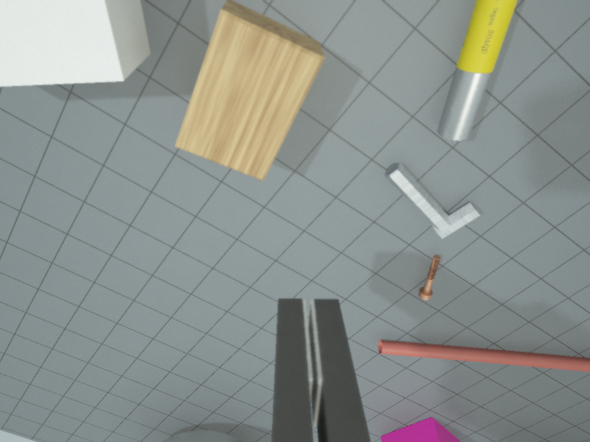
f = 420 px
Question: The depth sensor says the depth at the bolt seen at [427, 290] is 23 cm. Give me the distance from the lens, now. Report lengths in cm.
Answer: 23

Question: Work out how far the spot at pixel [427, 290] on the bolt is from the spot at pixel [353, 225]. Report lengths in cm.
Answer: 6

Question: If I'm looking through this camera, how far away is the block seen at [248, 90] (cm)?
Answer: 14

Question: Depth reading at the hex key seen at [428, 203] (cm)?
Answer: 19

